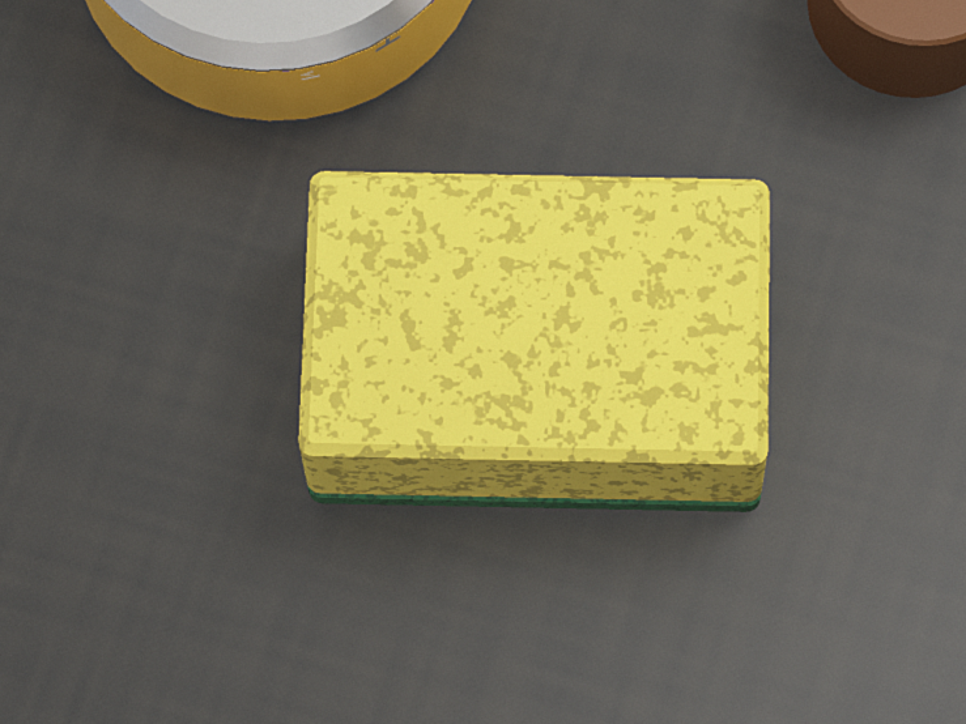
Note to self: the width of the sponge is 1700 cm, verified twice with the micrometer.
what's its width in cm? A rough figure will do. I think there's been a mix-up: it looks like 9 cm, not 1700 cm.
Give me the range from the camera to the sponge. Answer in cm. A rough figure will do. 79 cm
